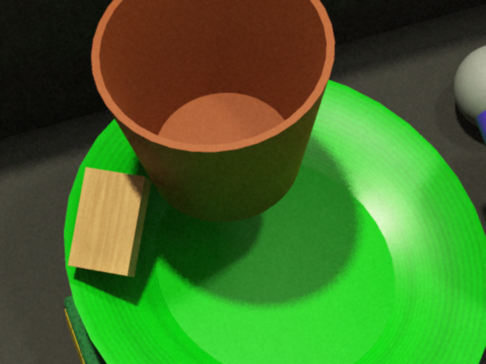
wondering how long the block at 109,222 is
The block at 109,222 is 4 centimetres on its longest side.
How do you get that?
Actual size = 4.0 cm, as given
There's nothing to calculate: the length is 4.0 cm.
